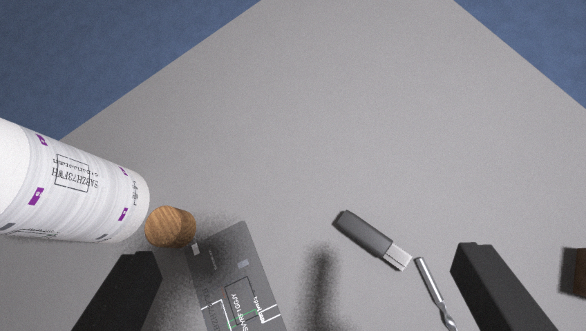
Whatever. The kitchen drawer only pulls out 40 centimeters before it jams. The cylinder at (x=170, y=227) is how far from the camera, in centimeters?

23

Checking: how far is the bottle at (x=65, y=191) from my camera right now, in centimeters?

19.4

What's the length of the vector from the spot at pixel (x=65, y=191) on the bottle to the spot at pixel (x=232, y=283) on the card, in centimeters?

12.4

